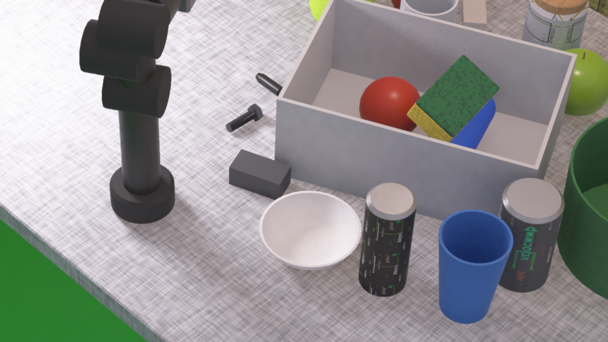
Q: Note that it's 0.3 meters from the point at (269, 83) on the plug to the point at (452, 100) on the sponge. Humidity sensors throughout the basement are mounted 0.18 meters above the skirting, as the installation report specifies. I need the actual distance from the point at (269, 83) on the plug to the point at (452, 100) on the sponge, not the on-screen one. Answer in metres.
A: 0.3 meters
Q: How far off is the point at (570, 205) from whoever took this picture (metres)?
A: about 1.9 meters
